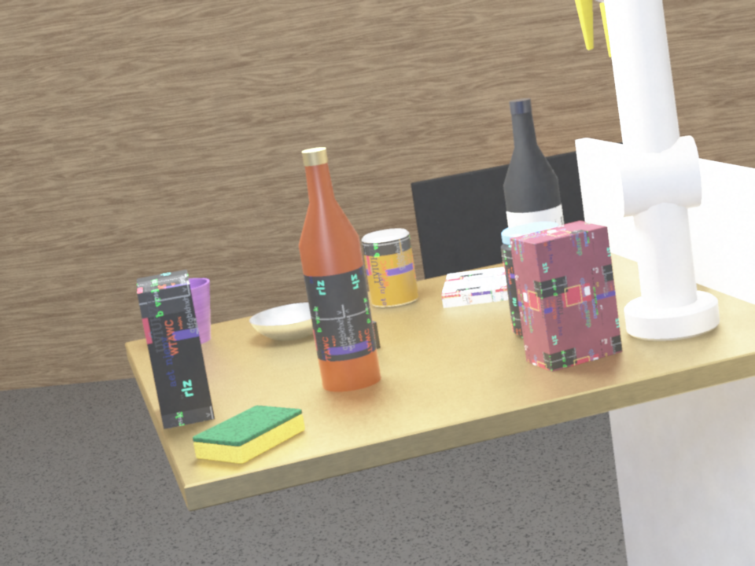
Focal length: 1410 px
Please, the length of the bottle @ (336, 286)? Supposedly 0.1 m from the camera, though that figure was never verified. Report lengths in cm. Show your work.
Distance from the camera ~ 174.3 cm
Endpoints: (313, 148), (353, 389)
Span in pixels = sqrt((353 - 313)**2 + (389 - 148)**2) = 244 px
Actual span = distance from the camera * span in pixels / focal length = 174.3 * 244 / 1410 = 30.2 cm
